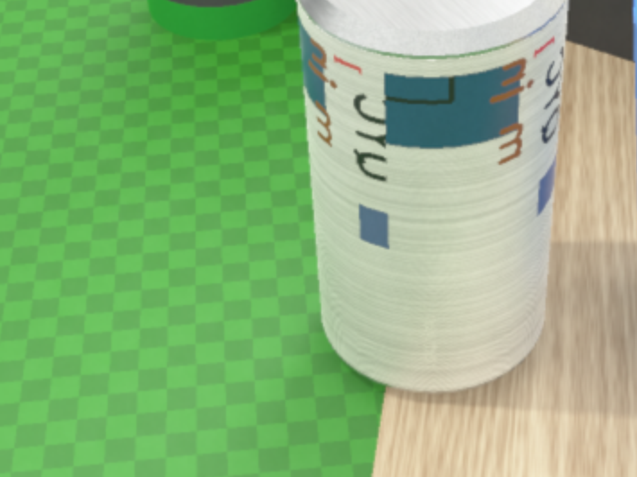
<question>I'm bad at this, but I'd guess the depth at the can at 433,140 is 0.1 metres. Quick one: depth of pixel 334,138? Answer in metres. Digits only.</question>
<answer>0.34</answer>
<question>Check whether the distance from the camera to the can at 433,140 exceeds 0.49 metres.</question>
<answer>no</answer>
